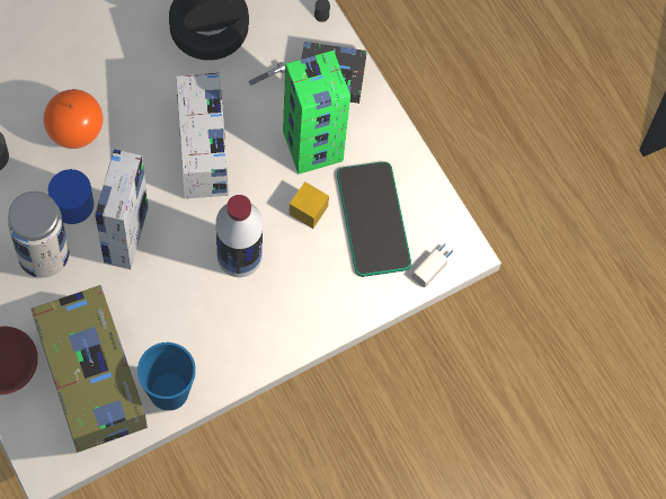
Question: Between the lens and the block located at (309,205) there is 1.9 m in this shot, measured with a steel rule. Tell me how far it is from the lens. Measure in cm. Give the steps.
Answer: Distance from the camera ≈ 190.0 cm, as given
Answer: 190.0 cm
